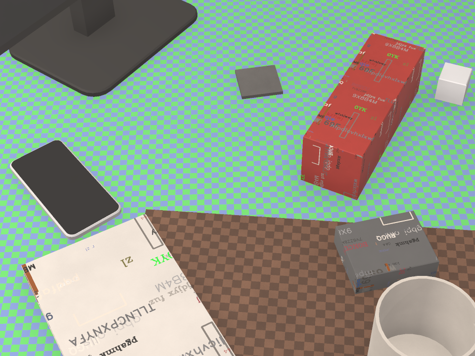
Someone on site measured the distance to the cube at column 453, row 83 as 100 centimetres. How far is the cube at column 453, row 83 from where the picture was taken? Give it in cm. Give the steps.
Distance ≈ 100.0 cm (from the question)
There's nothing to calculate: the depth is 100.0 cm.
